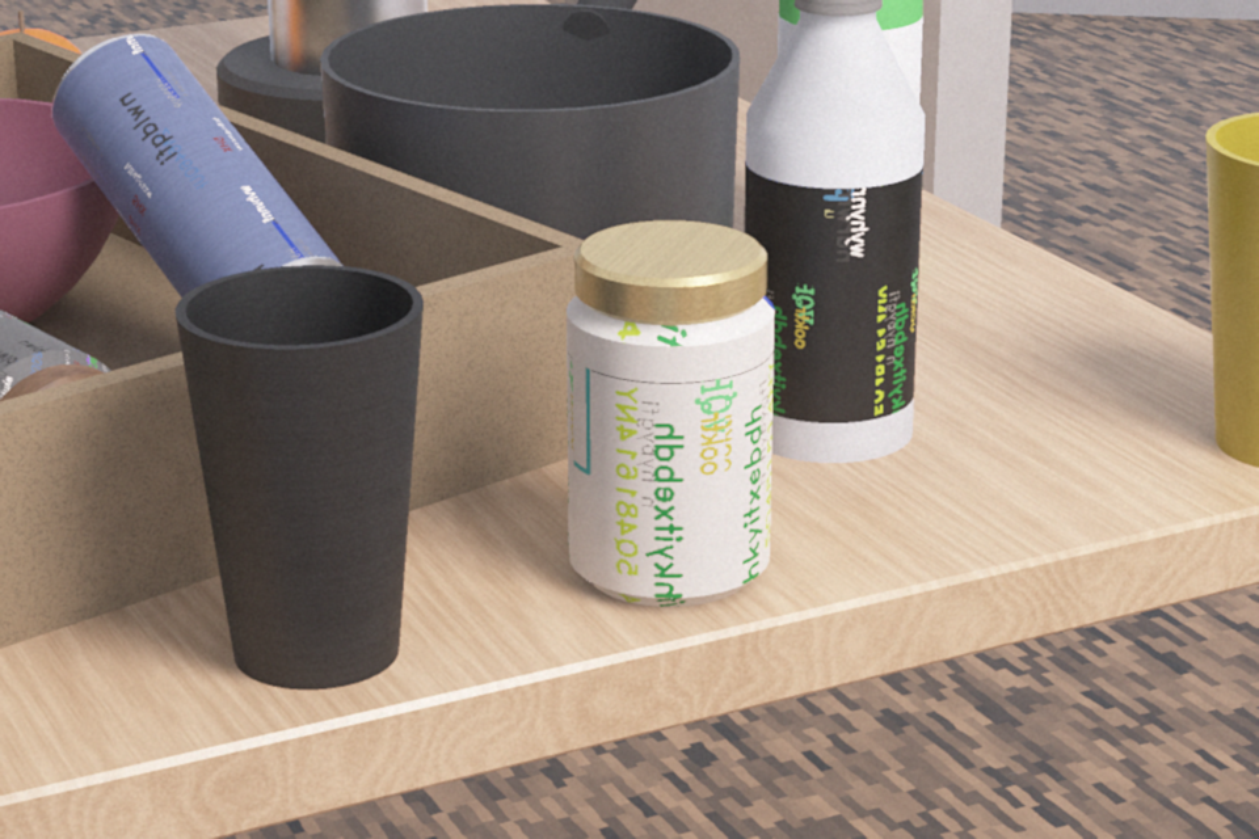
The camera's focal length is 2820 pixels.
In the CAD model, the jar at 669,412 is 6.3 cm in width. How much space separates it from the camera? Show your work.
Actual size ≈ 6.3 cm (from the question)
Opposite edges: (568, 413), (771, 413)
Size in the image = 771 − 568 = 203 px
Distance from the camera = focal length × actual size ÷ size in the image = 2820 × 6.3 ÷ 203 = 87.5 cm
